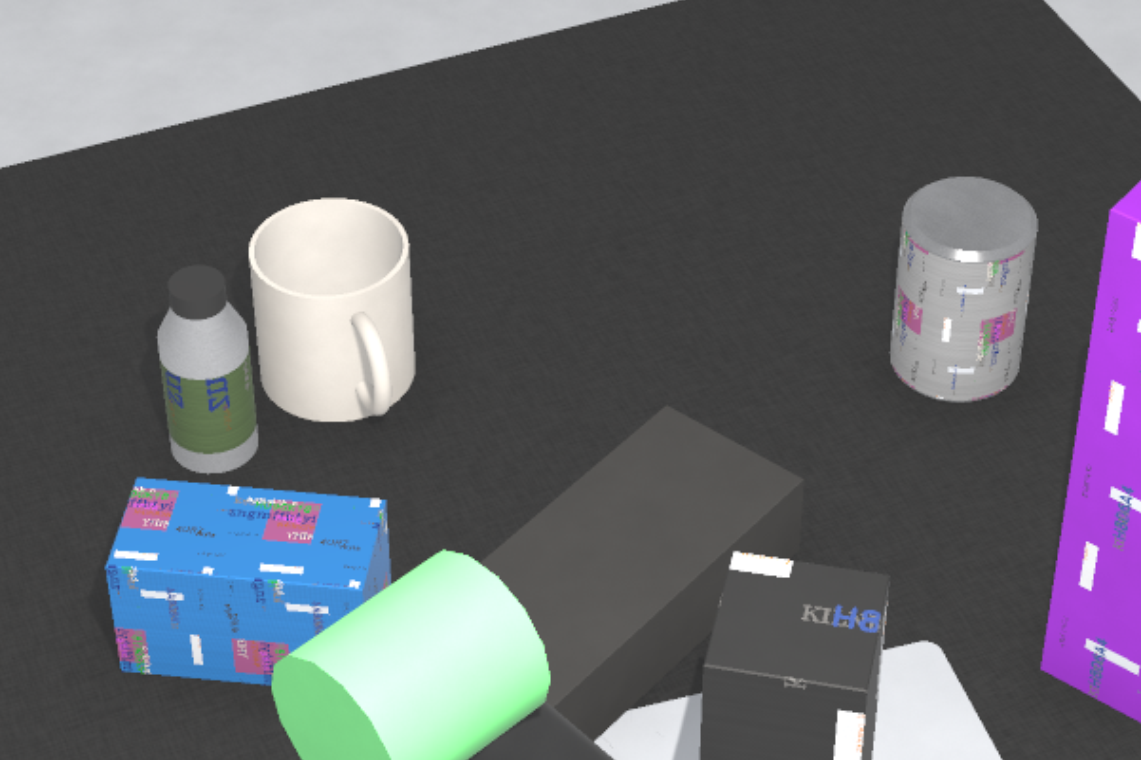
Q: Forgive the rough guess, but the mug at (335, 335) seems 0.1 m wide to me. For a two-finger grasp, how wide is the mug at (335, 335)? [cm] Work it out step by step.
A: Depth ≈ 160.7 cm
Edge pixels: (256, 314), (411, 305)
Size in pixels = √((411 - 256)² + (314 - 305)²) = 155 px
Focal length ≈ 2920 px
Real size = depth × size in pixels / focal length = 160.7 × 155 / 2920 = 8.5 cm
